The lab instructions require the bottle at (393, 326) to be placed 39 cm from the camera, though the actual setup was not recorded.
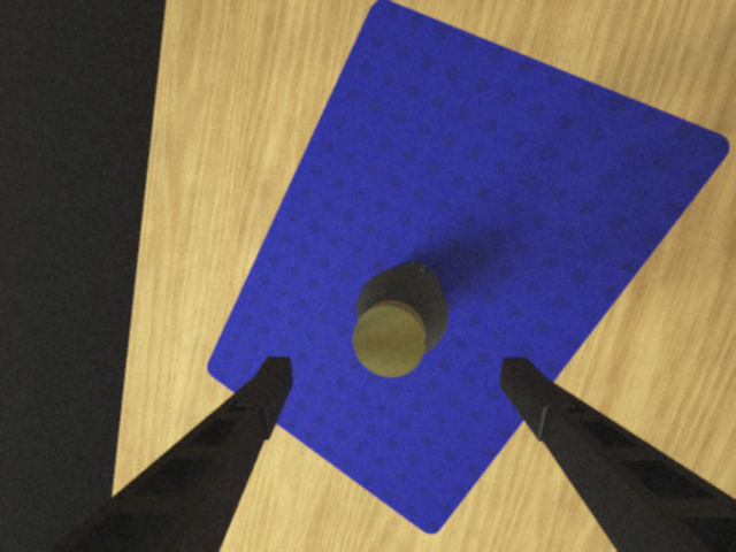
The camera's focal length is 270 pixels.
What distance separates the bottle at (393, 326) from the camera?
10.8 cm
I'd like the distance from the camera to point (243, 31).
29.5 cm
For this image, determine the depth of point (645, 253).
23 cm
